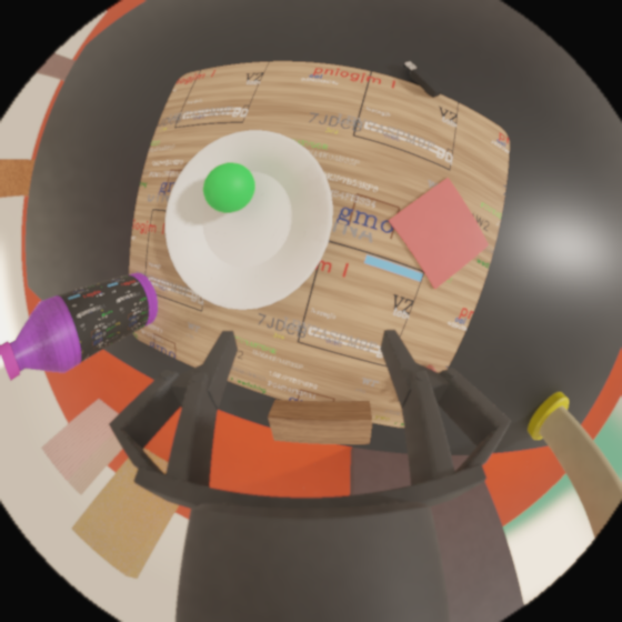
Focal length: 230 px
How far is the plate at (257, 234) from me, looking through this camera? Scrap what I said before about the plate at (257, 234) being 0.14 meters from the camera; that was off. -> 0.185 meters
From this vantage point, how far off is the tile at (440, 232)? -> 0.165 meters
